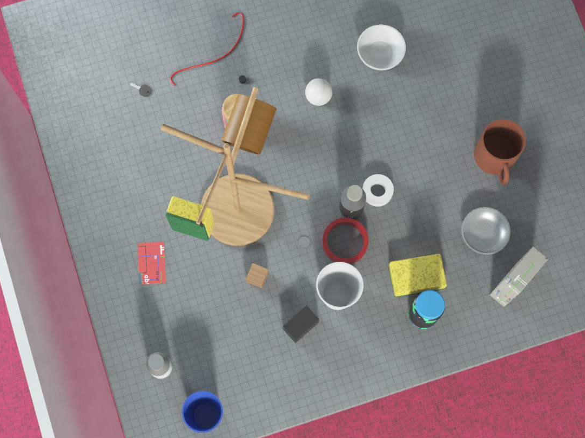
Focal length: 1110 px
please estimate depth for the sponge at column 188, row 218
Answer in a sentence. It's 1.9 m away.
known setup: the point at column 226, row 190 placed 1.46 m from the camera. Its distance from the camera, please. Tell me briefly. Based on your figure, 1.46 m.
